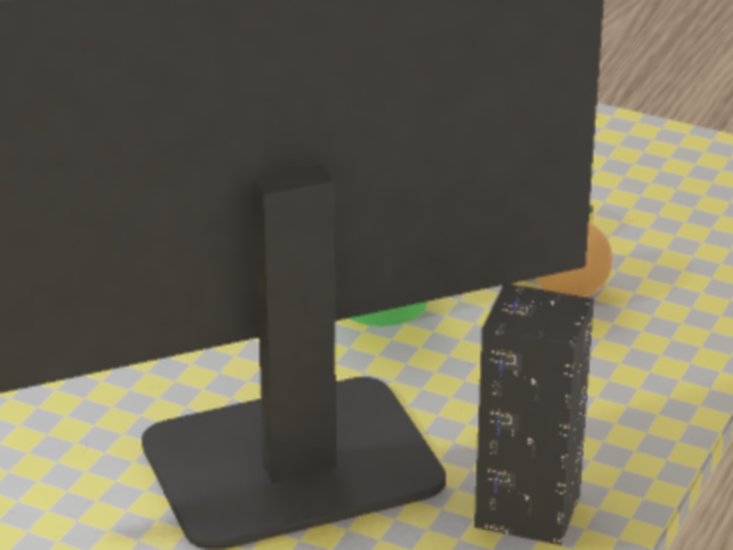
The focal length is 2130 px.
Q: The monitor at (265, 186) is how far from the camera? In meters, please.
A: 1.6 meters
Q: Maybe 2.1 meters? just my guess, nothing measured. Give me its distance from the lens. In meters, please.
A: 1.6 meters
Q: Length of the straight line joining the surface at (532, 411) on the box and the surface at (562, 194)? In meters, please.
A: 0.2 meters
